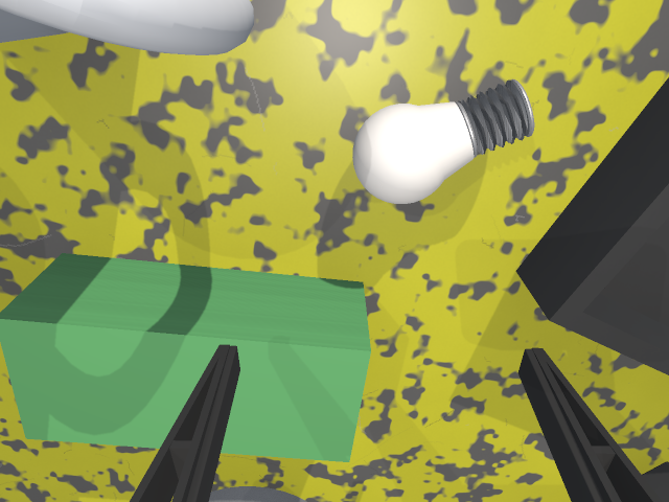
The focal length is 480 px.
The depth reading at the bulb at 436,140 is 0.13m.
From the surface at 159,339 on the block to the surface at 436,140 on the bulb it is 0.1m.
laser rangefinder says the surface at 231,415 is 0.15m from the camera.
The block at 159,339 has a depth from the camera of 0.14m.
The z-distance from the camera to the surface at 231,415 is 0.15m.
